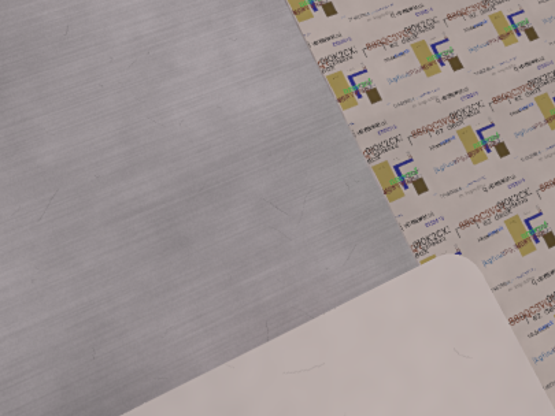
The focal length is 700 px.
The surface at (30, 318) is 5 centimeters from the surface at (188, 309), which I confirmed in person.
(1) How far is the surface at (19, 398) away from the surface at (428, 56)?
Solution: 104 centimeters
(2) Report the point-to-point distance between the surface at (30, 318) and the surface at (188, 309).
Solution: You said it's 5 centimeters.
